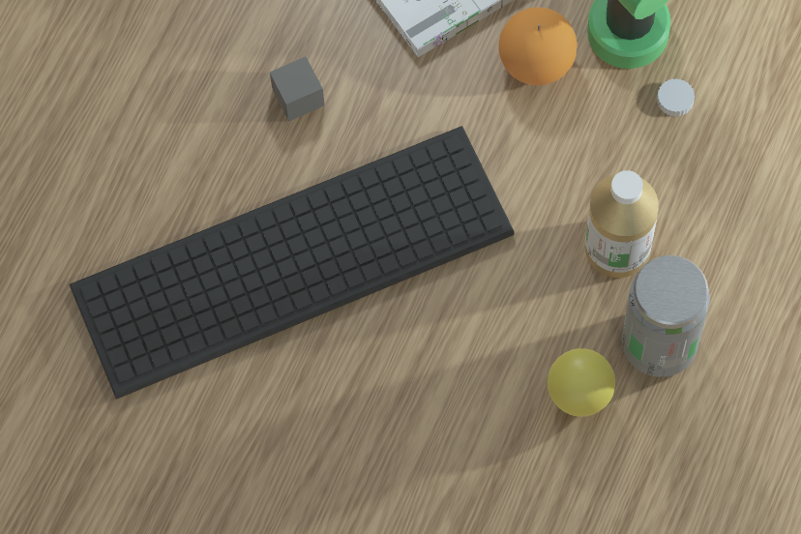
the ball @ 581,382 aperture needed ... 0.07 metres.
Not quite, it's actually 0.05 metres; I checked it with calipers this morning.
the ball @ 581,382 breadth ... 0.05 metres.
